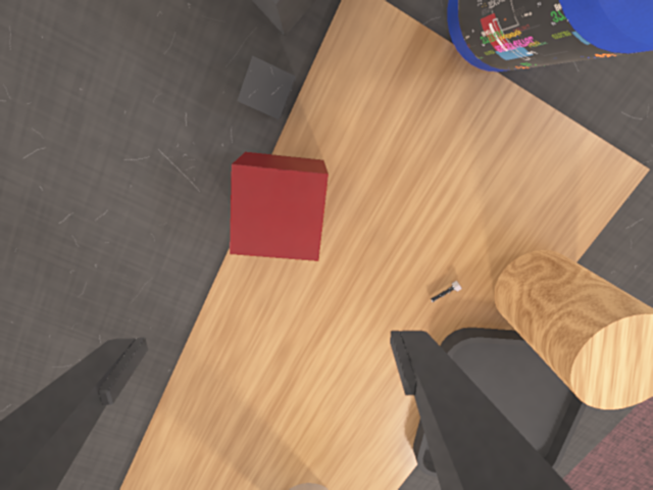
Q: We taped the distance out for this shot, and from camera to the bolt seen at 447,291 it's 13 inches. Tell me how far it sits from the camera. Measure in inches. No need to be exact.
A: 13 inches
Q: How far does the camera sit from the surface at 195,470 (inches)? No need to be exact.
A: 16 inches
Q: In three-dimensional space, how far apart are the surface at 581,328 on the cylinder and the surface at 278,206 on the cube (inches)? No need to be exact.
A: 8 inches
